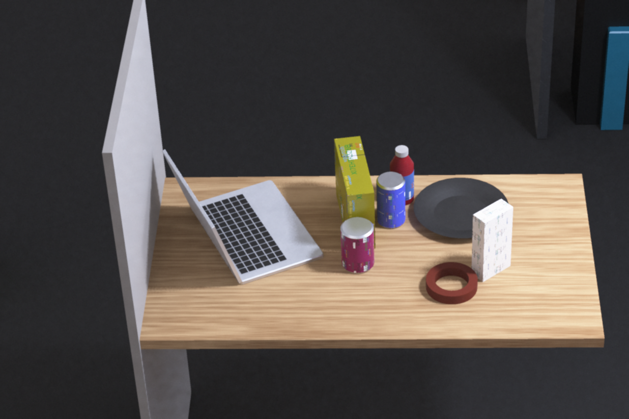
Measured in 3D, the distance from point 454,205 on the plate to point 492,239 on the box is 0.28 metres.
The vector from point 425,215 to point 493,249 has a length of 0.26 metres.
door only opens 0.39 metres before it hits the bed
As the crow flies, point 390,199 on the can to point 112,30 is 2.35 metres.
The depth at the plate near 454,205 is 4.08 metres.
